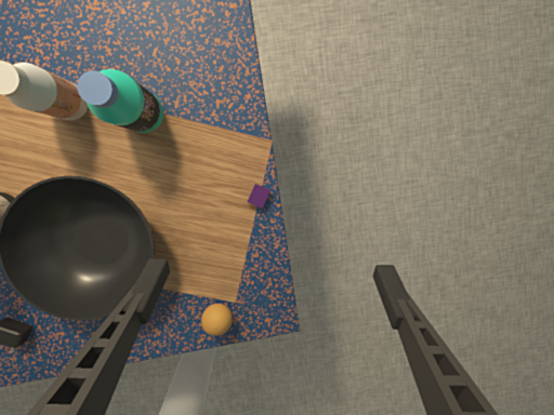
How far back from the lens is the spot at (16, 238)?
13.5 in

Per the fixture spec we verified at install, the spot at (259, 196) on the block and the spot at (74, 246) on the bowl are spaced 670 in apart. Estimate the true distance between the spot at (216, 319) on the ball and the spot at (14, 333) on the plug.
10.5 in

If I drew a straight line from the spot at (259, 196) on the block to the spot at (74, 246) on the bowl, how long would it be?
About 10.1 in, going by the photo. Is 670 in a typo?

